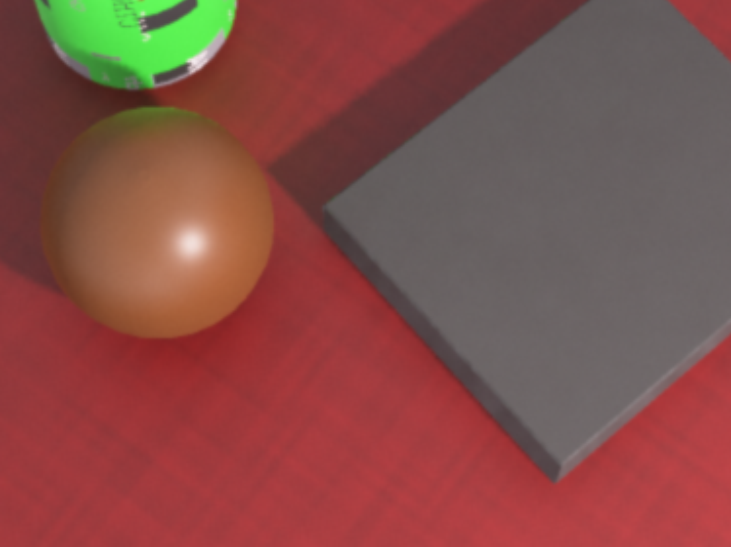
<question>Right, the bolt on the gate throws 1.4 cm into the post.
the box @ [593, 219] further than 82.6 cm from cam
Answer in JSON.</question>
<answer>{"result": false}</answer>
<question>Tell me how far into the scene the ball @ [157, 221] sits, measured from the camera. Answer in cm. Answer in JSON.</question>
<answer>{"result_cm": 49.4}</answer>
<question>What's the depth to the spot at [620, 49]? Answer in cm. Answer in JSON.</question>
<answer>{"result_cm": 56.1}</answer>
